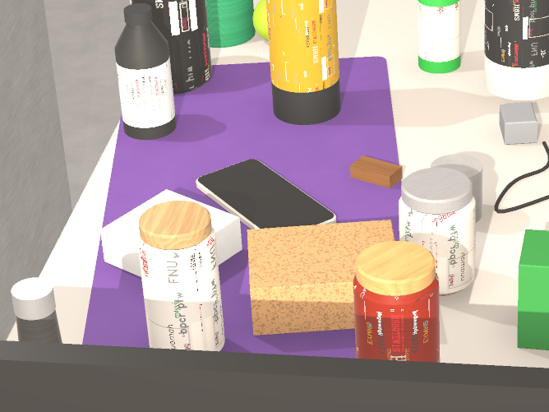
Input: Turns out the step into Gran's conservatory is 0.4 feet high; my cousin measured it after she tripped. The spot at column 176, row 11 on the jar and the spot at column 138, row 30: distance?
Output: 0.3 feet.
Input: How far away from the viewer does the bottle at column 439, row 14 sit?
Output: 6.5 feet.
